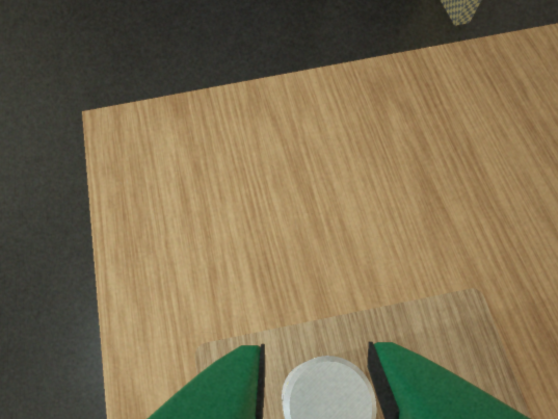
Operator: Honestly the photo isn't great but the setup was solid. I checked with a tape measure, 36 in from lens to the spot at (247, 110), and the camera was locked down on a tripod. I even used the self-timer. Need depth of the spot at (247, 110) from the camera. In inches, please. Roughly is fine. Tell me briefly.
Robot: It's 36 in, as stated.
